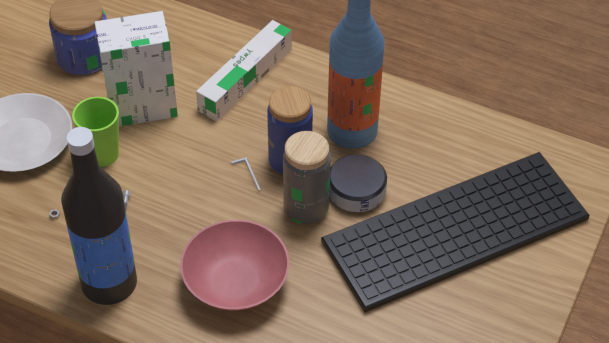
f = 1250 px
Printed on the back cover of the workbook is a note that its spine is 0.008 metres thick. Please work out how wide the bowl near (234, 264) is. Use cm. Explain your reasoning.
Distance ≈ 167.5 cm
Edge pixels: (180, 265), (289, 265)
Apparent size = 289 − 180 = 109 px
True size = distance × apparent size ÷ focal length = 167.5 × 109 ÷ 1250 = 14.6 cm
